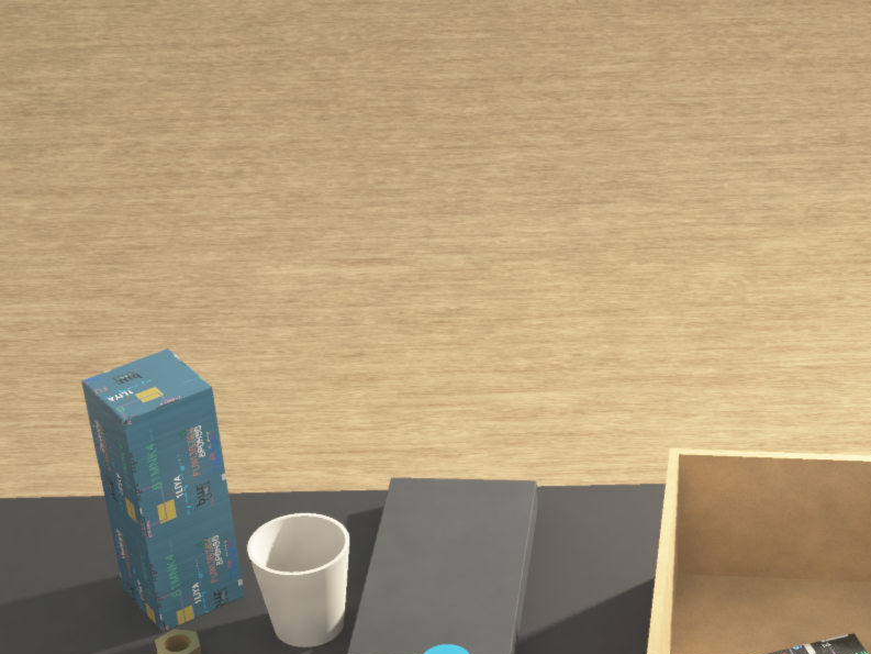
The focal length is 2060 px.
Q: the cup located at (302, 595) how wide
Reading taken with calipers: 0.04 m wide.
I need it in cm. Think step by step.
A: True span ≈ 4.0 cm (as stated)
There's nothing to calculate: the width is 4.0 cm.
